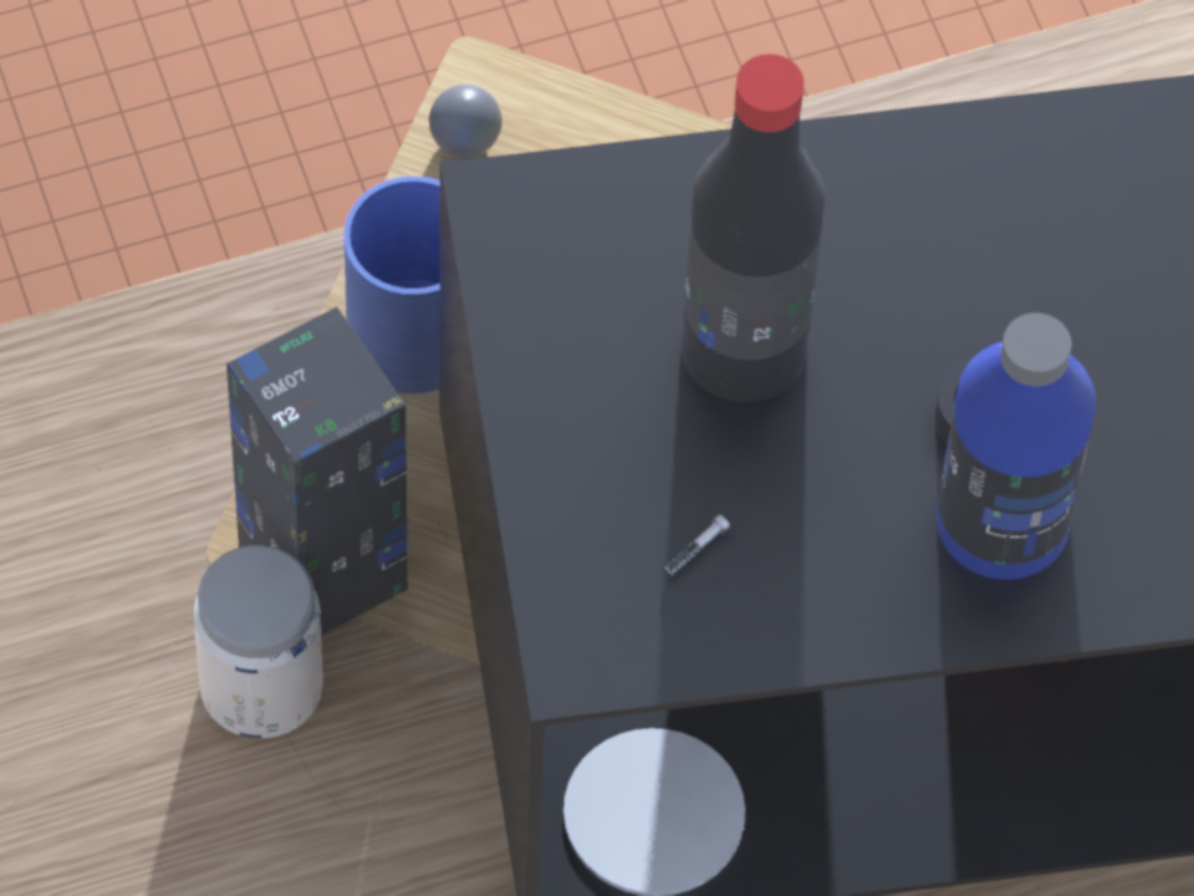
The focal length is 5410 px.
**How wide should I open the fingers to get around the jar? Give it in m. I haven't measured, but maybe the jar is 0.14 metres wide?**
0.06 metres

